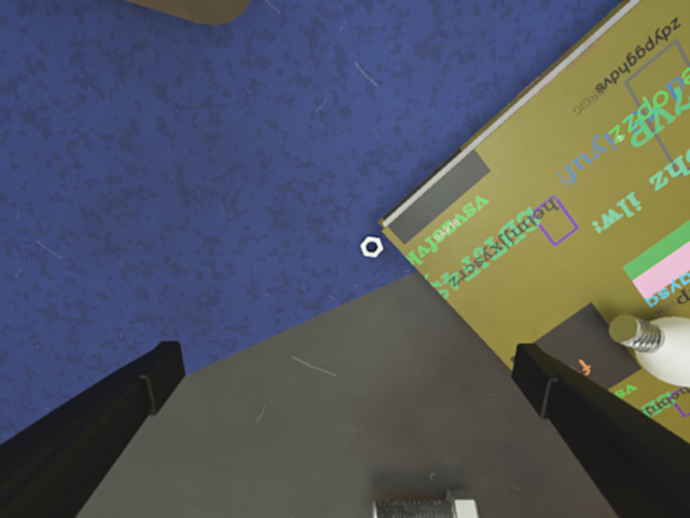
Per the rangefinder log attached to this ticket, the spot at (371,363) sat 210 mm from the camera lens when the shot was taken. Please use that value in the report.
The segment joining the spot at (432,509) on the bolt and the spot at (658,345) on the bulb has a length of 180 mm.
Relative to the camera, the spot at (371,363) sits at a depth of 210 mm.
